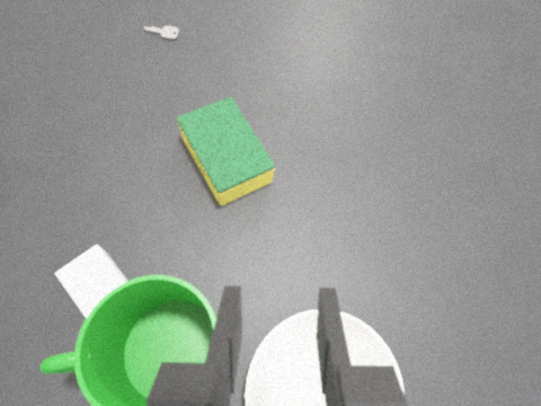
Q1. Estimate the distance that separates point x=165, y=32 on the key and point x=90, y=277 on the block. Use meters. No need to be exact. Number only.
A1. 0.34

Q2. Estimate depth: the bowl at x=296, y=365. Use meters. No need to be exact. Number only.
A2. 0.33

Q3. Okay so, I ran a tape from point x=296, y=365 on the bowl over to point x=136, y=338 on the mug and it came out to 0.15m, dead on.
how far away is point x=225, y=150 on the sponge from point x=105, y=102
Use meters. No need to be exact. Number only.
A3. 0.18

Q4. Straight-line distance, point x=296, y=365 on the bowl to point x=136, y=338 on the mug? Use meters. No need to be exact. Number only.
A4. 0.15

